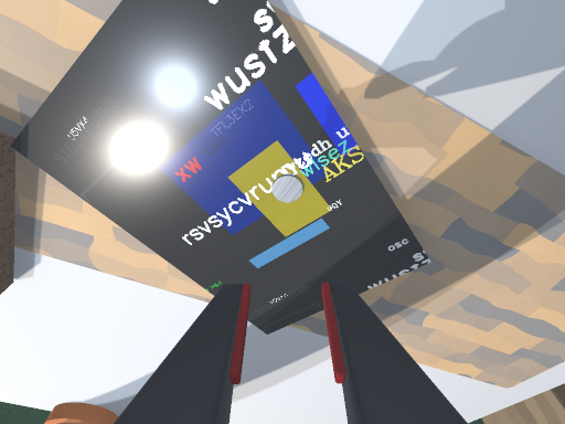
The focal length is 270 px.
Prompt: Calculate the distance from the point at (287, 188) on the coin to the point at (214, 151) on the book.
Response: 4.7 cm or so.

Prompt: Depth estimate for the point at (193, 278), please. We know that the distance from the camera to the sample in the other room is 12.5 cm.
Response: 21.2 cm.

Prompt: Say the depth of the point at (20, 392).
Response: Somewhere near 35.4 cm.

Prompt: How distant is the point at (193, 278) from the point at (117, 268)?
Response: About 6.7 cm, straight-line.

